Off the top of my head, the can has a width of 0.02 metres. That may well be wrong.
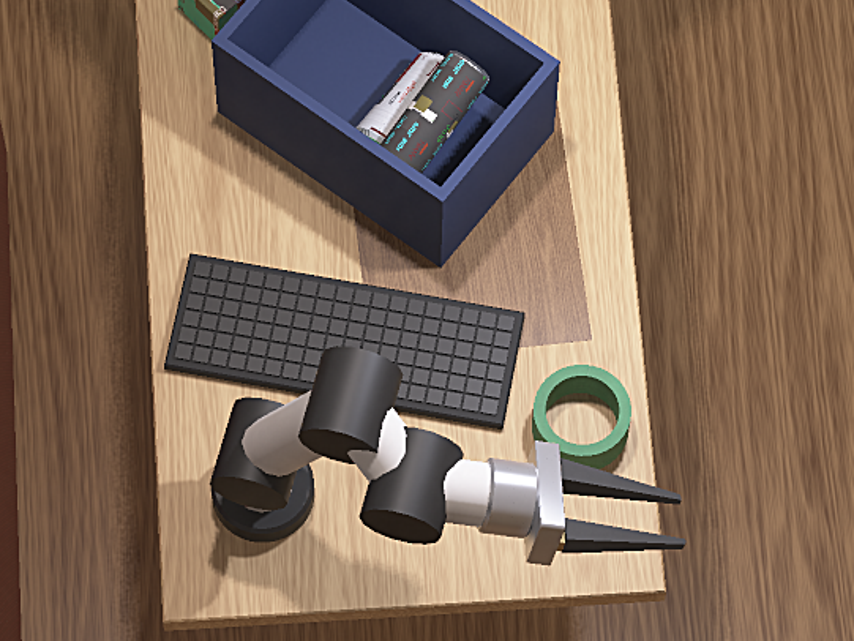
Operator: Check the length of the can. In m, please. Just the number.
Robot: 0.13
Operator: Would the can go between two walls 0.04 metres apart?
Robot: No.
